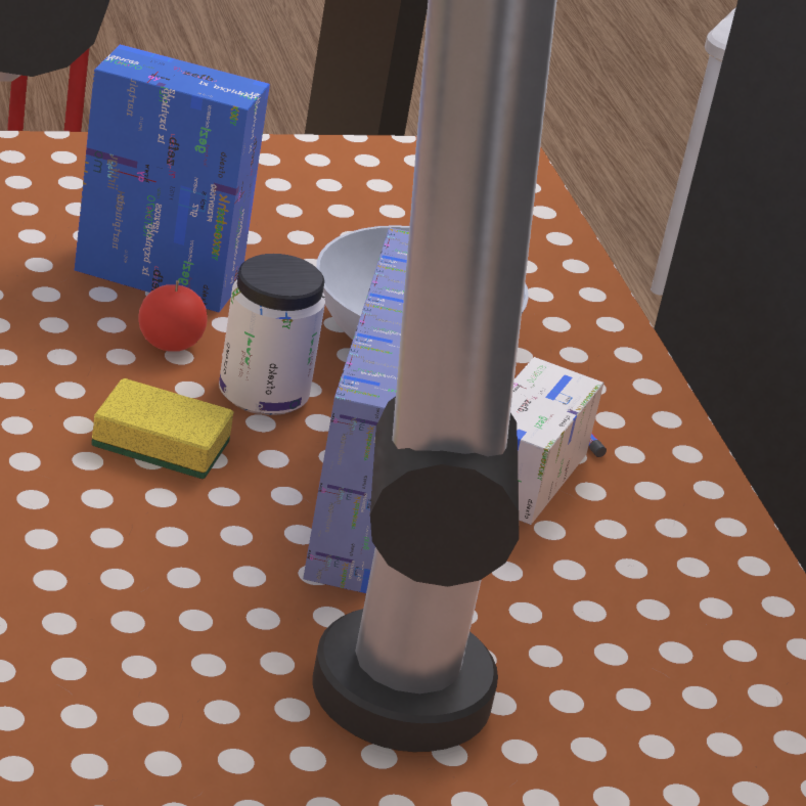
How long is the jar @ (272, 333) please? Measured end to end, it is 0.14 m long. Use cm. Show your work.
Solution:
True span = 14.0 cm (your figure)
So the length is 14.0 cm.
